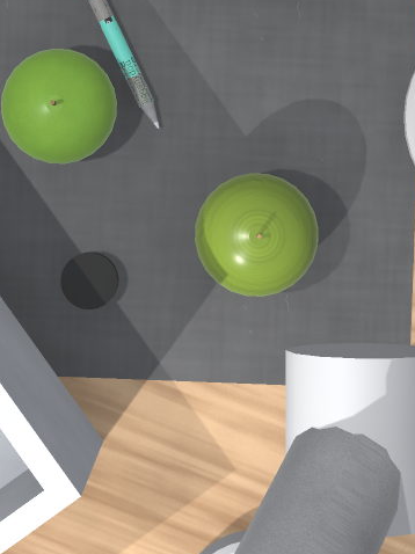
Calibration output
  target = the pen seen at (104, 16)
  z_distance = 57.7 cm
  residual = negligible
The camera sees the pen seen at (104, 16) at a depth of 57.7 cm.
